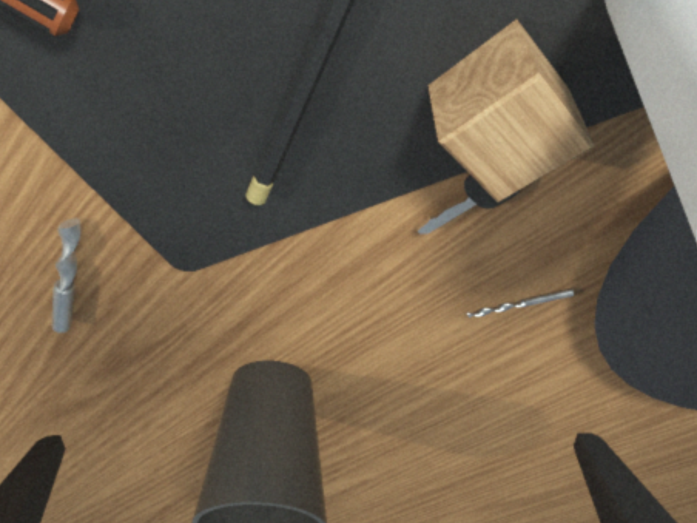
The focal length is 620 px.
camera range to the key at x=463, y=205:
277 mm
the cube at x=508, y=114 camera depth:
203 mm
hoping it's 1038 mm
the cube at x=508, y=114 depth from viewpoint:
203 mm
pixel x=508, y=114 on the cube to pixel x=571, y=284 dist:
151 mm
